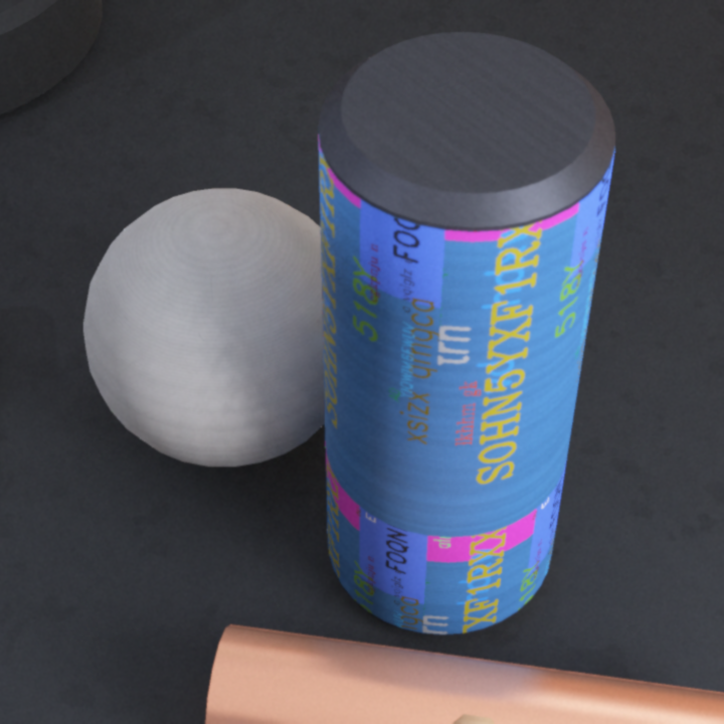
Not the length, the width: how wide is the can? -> 5.1cm
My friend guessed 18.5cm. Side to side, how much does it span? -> 5.1cm
